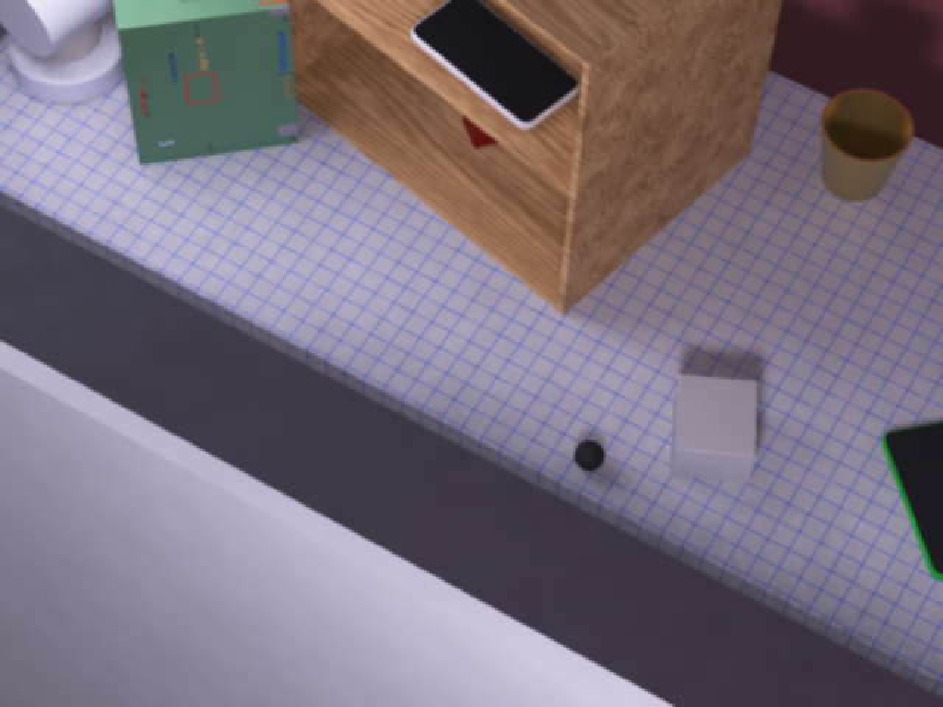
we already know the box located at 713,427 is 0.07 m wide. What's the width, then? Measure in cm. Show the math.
Real size ≈ 7.0 cm (given)
So the width is 7.0 cm.
